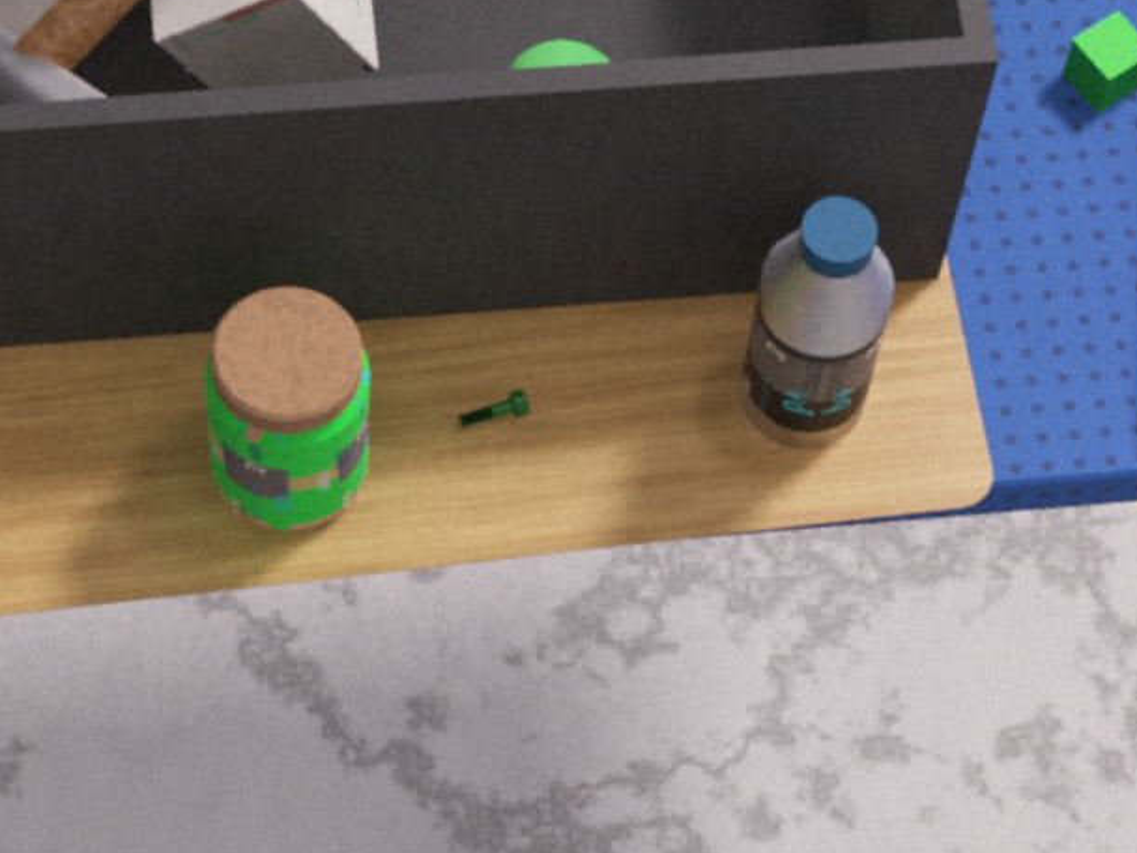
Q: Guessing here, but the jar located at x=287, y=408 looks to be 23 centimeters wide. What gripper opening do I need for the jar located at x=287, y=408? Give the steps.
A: Depth ≈ 156.8 cm
Opposite edges: (209, 413), (367, 403)
Span in the image = √((367 - 209)² + (413 - 403)²) = 158 px
Focal length ≈ 3910 px
Actual span = depth × span in the image / focal length = 156.8 × 158 / 3910 = 6.3 cm
